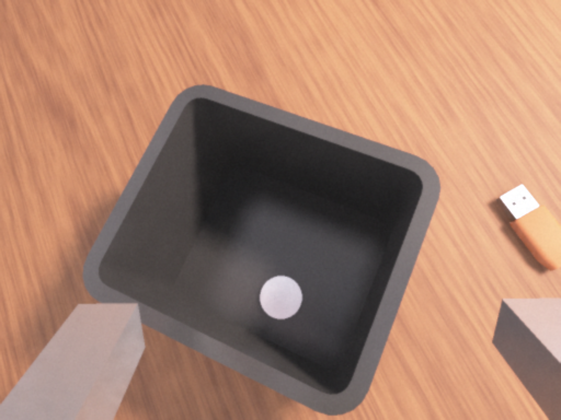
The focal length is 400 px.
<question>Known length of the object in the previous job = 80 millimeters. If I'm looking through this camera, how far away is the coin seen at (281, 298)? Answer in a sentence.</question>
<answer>The camera is separated from the coin seen at (281, 298) by 179 millimeters.</answer>
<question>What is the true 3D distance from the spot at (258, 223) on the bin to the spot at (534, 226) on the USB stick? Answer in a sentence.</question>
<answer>From the spot at (258, 223) on the bin to the spot at (534, 226) on the USB stick it is 122 millimeters.</answer>
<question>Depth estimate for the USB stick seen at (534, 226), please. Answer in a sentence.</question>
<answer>The range from the camera to the USB stick seen at (534, 226) is 173 millimeters.</answer>
